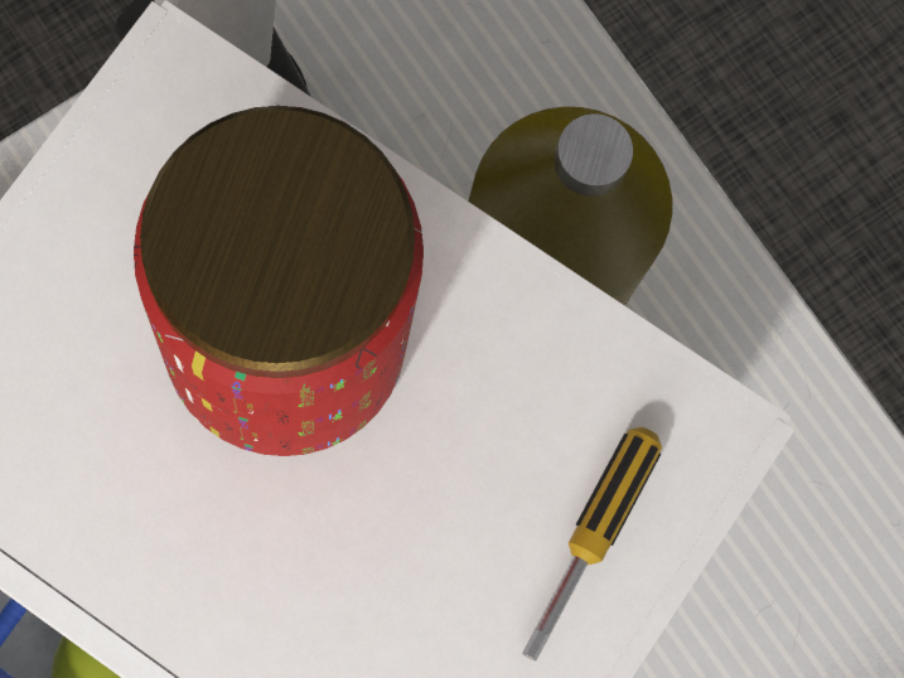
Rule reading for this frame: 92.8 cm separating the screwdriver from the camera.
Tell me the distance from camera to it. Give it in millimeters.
928 millimetres

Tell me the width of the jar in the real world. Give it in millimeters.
109 millimetres

